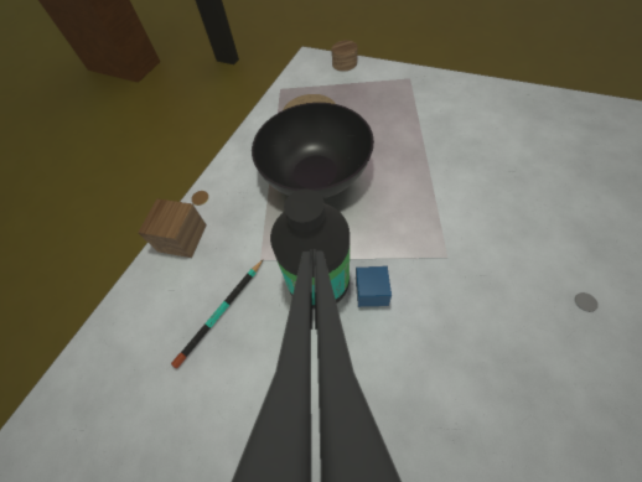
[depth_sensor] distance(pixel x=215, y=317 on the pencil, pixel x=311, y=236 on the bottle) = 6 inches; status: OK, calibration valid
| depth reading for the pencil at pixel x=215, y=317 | 12.9 inches |
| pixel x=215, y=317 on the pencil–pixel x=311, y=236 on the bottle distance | 6 inches |
